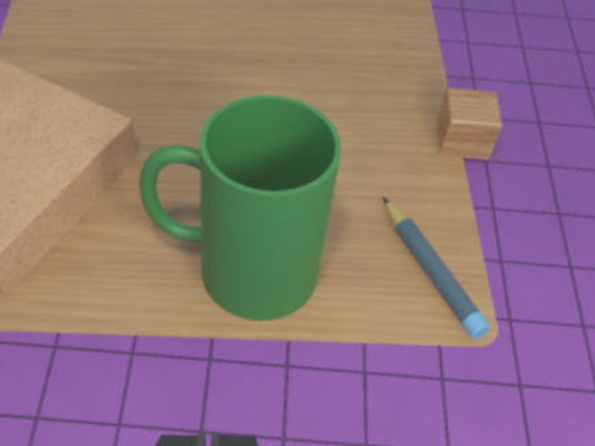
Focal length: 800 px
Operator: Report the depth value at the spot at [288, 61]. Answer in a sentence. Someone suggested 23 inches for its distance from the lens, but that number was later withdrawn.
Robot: The spot at [288, 61] is at a depth of 25 inches.
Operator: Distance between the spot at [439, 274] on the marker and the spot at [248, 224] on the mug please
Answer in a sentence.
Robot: Measured in 3D, the distance from the spot at [439, 274] on the marker to the spot at [248, 224] on the mug is 5.7 inches.
